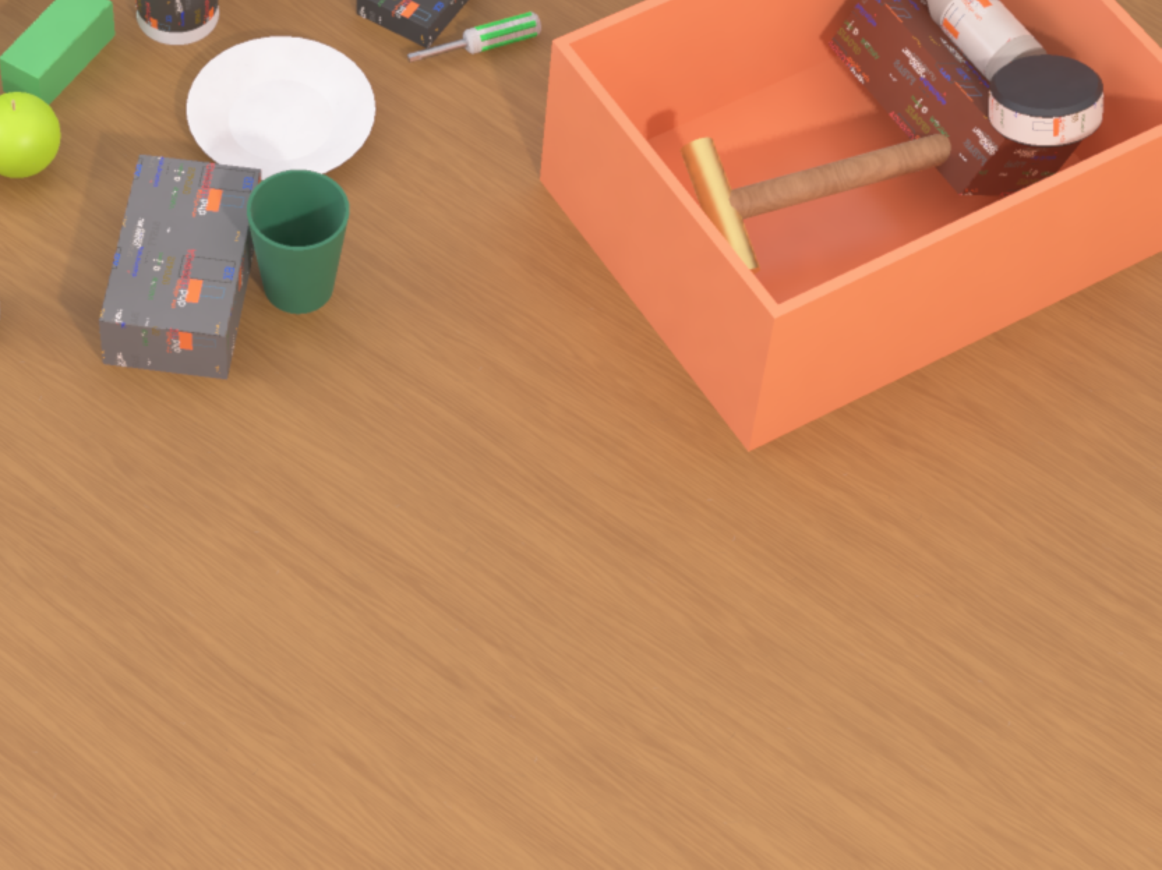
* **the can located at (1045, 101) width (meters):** 0.08
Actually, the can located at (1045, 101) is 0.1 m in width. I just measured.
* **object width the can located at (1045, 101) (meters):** 0.1
